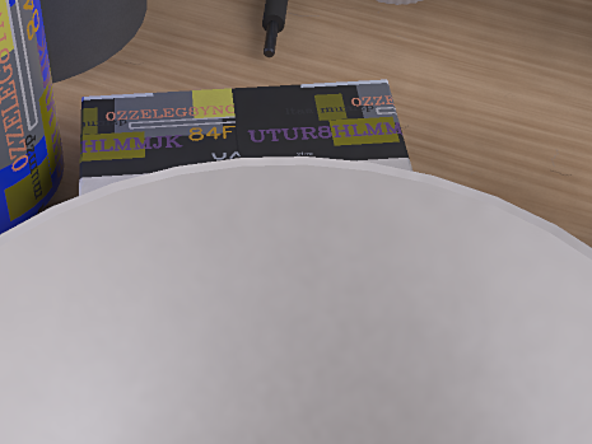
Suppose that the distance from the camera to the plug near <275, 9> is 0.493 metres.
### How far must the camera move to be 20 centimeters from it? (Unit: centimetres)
That comes to 29.3 centimeters.

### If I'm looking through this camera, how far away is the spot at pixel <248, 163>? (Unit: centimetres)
Depth: 32.5 centimeters.

